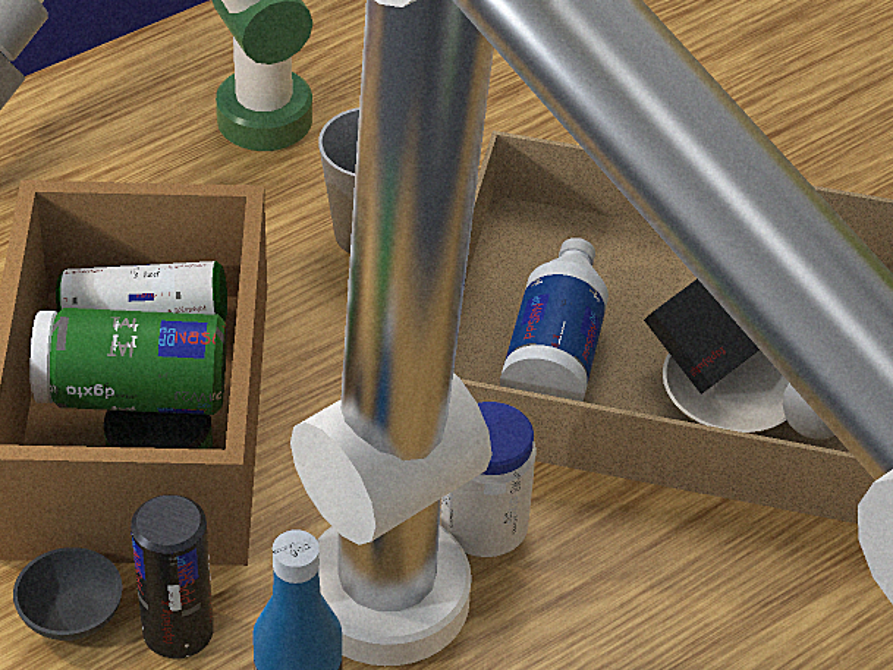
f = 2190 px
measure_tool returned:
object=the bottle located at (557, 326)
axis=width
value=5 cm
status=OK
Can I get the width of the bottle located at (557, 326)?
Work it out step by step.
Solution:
True span = 5.0 cm (given)
No estimate is needed, so the answer is 5.0 cm.
